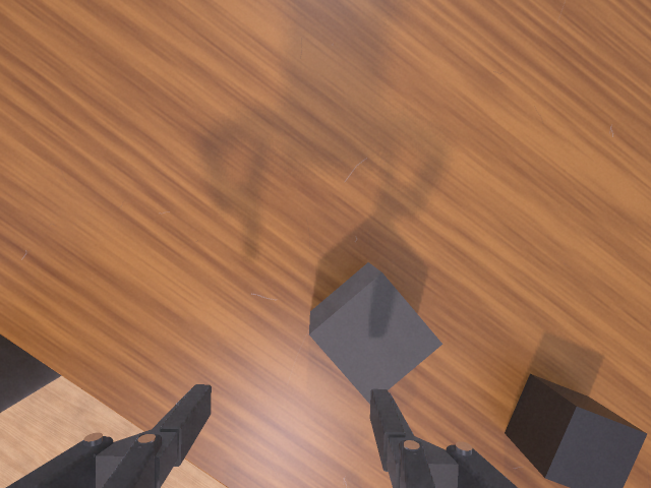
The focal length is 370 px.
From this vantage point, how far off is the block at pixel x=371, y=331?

Somewhere near 17.9 cm.

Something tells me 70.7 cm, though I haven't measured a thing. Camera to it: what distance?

I'd estimate 17.9 cm.

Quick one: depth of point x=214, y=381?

22.6 cm.

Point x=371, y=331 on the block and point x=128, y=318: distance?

Roughly 14.7 cm.

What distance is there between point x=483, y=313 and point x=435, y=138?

Straight line: 11.1 cm.

